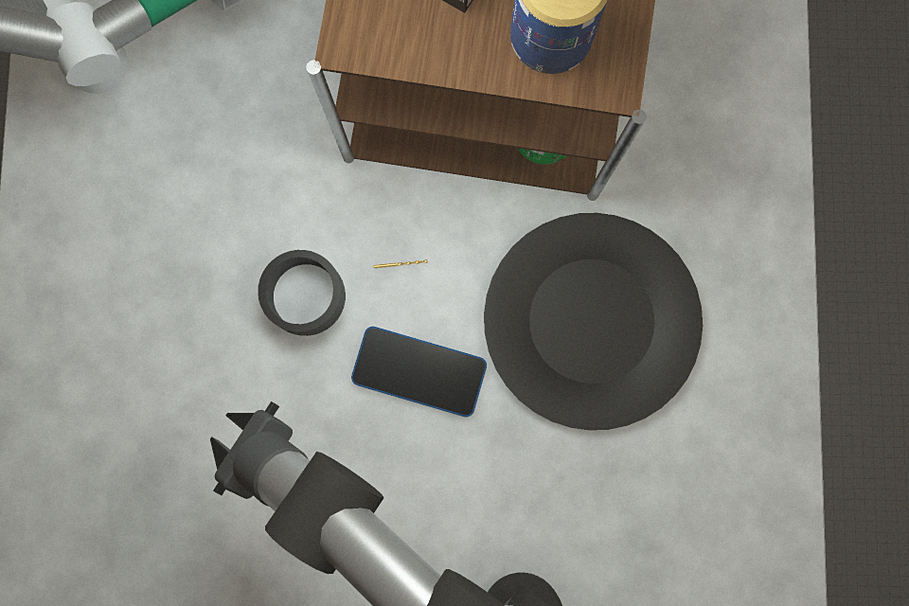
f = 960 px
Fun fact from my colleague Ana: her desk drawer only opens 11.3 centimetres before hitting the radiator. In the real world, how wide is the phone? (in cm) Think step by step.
Distance from the camera ≈ 111.1 cm
Edge pixels: (410, 401), (427, 342)
Span in the image = √((427 − 410)² + (401 − 342)²) = 61 px
Real span = distance from the camera × span in the image / focal length = 111.1 × 61 / 960 = 7.1 cm
